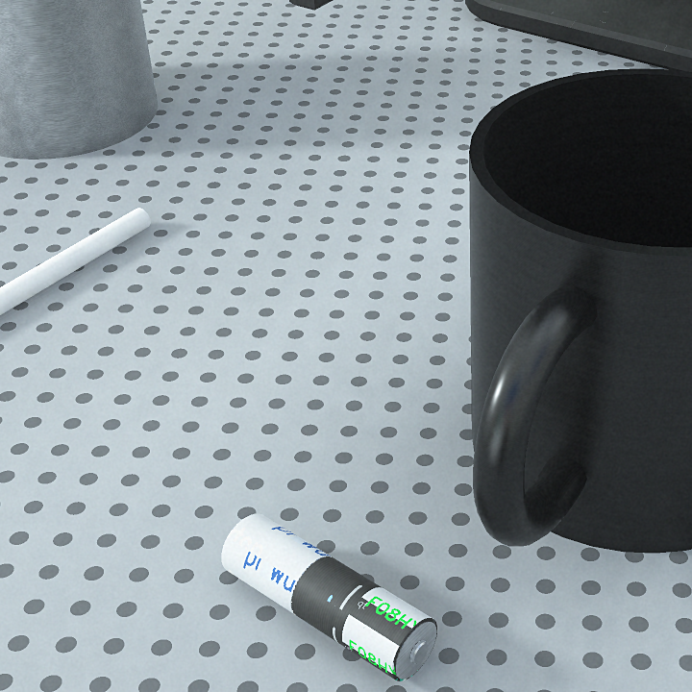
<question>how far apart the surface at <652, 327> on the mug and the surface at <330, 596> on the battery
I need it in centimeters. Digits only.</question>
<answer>8.6</answer>
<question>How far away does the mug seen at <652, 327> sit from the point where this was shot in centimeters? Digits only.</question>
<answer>25.5</answer>
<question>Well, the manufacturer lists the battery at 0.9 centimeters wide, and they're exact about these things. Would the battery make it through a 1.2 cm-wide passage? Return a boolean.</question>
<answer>True</answer>
